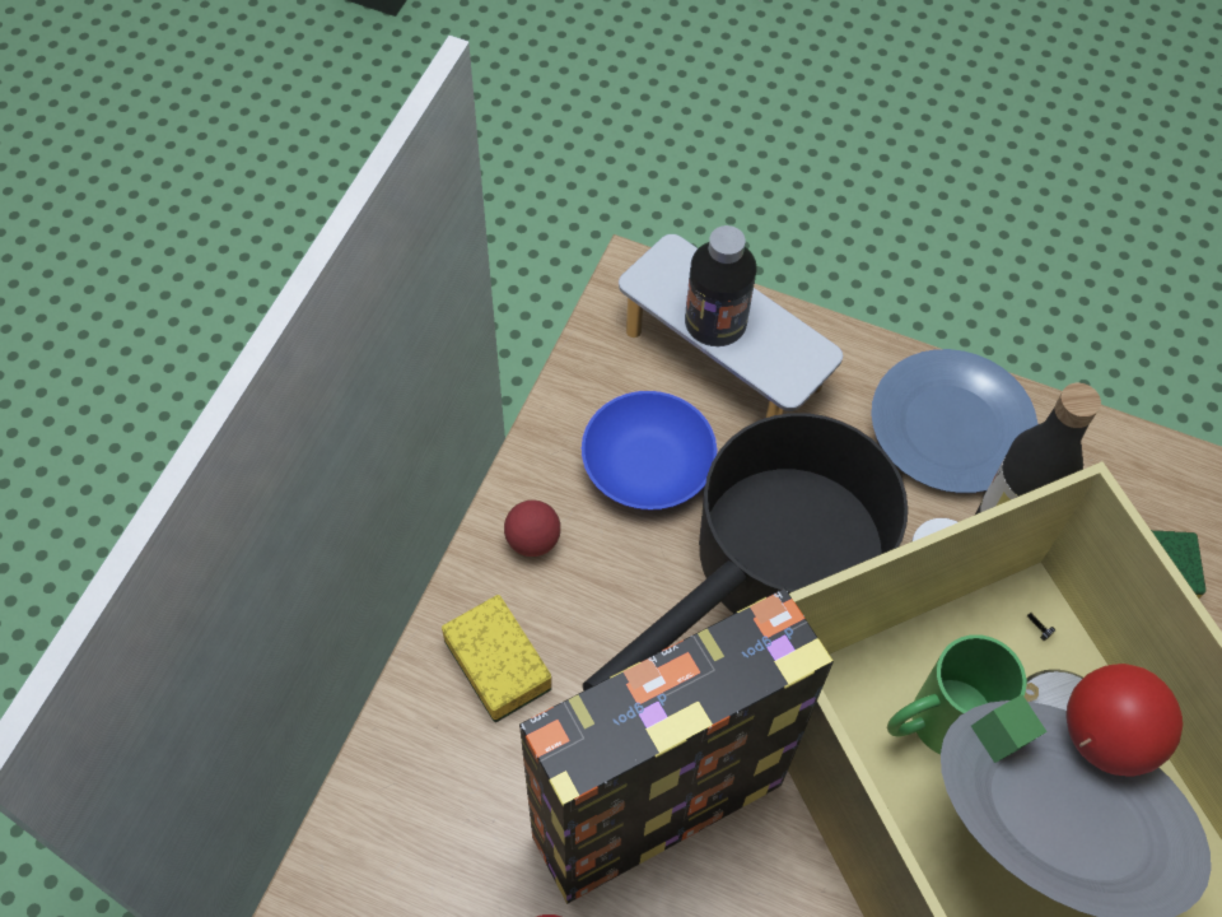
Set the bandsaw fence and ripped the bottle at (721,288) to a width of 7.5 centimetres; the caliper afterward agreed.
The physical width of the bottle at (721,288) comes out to 7.5 centimetres.
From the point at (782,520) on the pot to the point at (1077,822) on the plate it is 51.7 centimetres.
